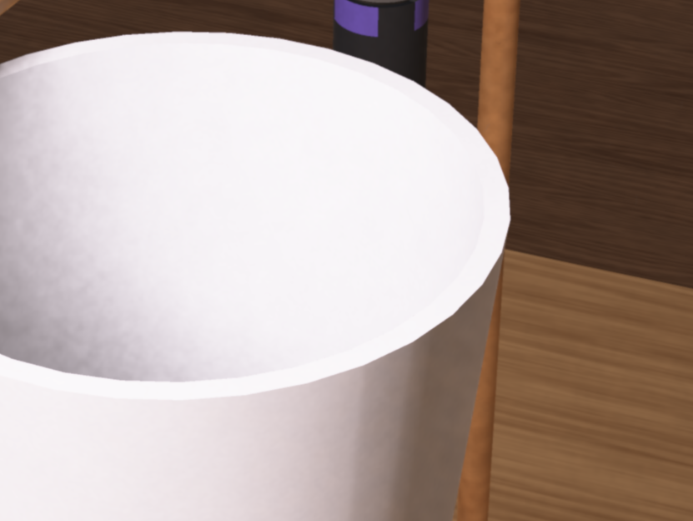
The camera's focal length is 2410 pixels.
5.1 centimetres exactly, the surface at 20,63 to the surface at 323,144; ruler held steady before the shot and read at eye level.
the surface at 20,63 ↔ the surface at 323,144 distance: 5.1 centimetres
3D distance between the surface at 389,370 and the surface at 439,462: 3.2 centimetres
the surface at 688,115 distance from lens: 317.8 centimetres
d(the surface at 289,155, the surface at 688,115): 282.1 centimetres
